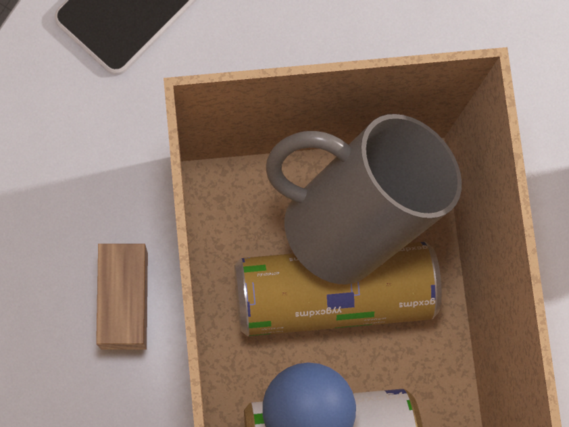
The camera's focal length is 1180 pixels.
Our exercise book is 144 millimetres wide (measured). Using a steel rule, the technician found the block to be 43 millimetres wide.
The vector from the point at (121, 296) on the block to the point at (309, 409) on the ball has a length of 220 millimetres.
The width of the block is 43 millimetres.
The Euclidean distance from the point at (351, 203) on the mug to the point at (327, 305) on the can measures 131 millimetres.
